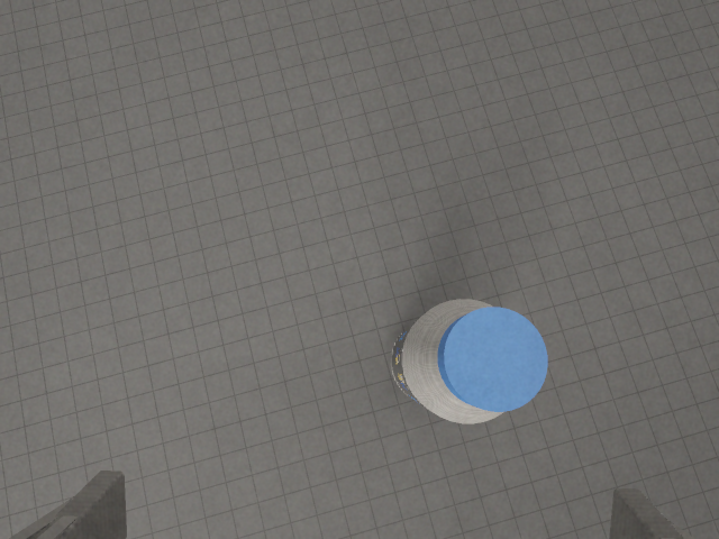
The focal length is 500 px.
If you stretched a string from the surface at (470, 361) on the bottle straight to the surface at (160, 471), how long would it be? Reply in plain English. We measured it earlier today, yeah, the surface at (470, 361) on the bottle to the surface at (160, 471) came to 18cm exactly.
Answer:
18cm
